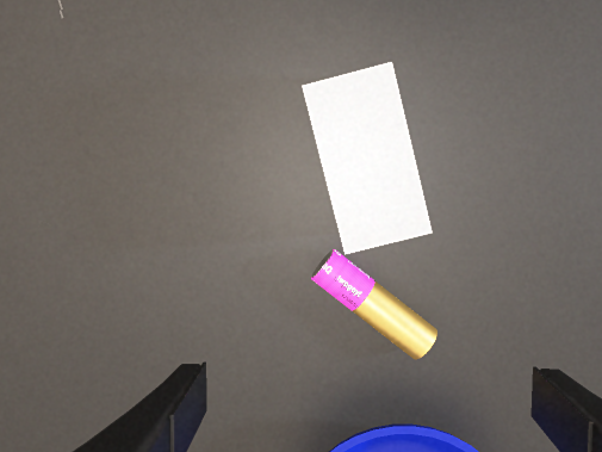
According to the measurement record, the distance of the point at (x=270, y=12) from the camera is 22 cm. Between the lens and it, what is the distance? 22 cm
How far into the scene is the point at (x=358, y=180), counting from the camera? Approx. 18.5 cm
